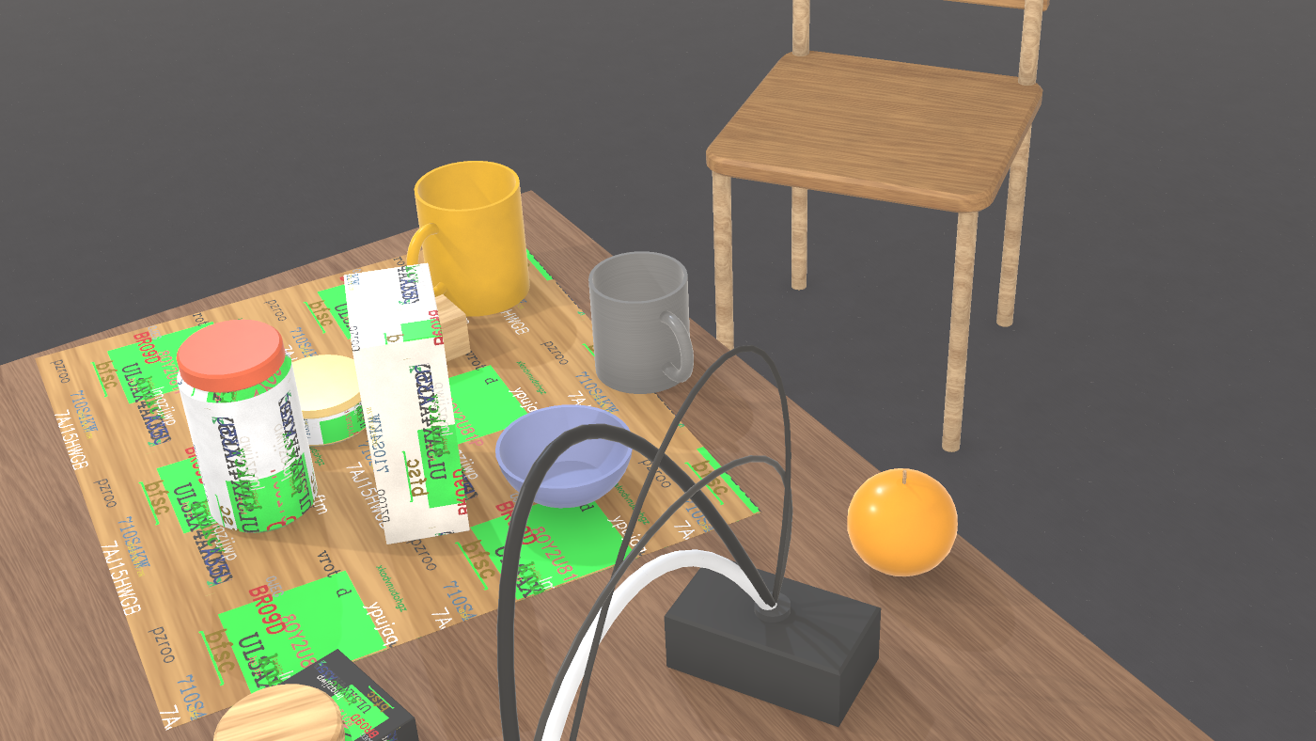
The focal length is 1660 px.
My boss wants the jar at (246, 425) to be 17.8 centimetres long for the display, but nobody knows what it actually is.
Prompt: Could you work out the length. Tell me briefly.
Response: around 15.6 centimetres

